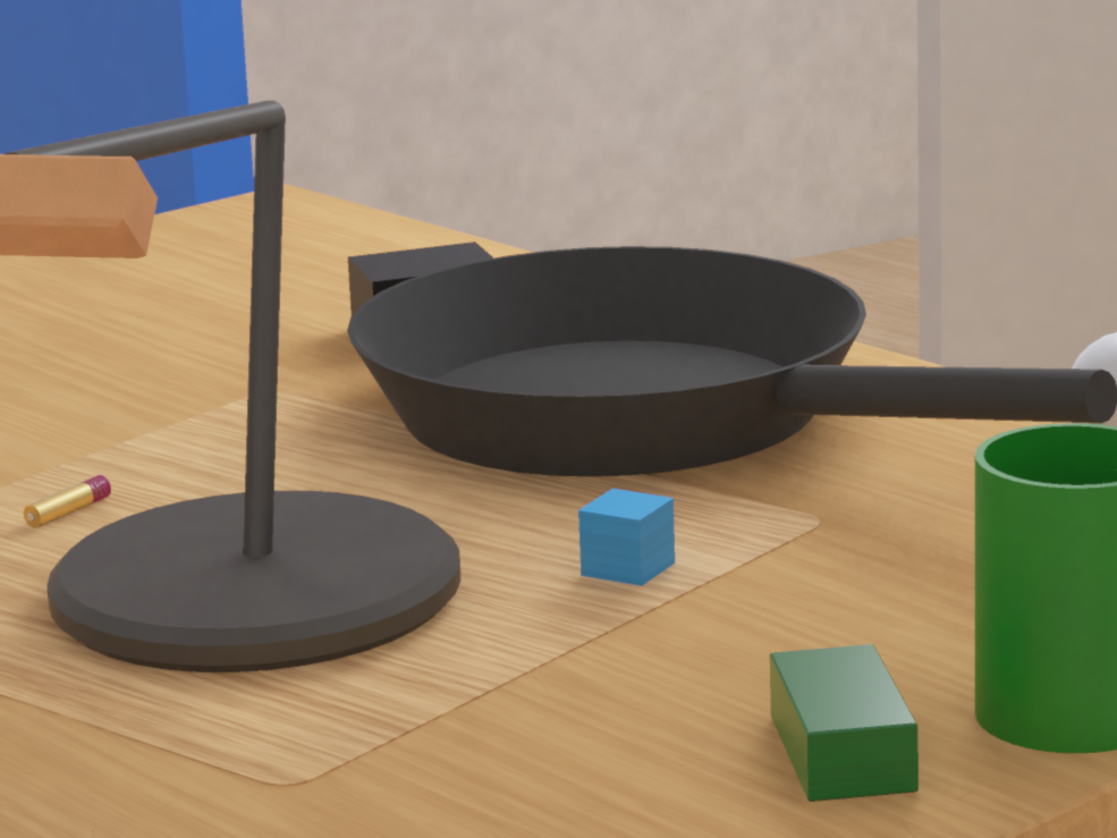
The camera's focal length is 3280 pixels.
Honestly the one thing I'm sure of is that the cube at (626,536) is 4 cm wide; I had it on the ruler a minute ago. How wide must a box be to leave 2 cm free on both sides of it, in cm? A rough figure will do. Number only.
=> 8
